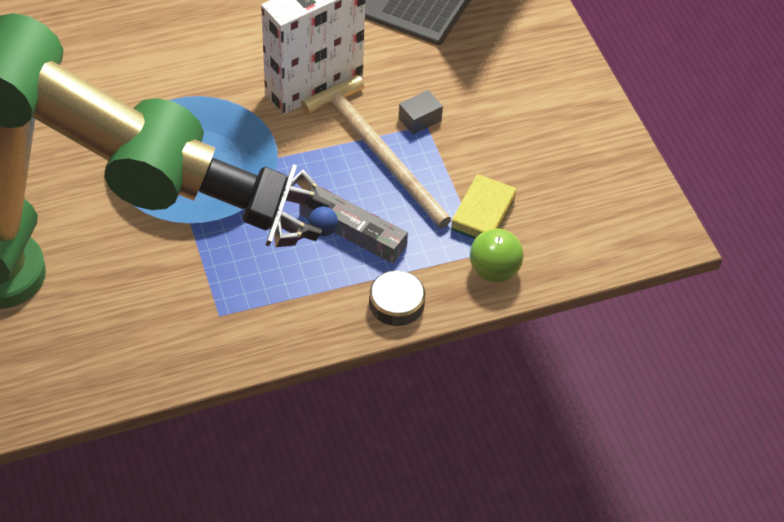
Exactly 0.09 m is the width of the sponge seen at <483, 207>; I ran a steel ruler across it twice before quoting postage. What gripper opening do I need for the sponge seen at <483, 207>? 0.09 m
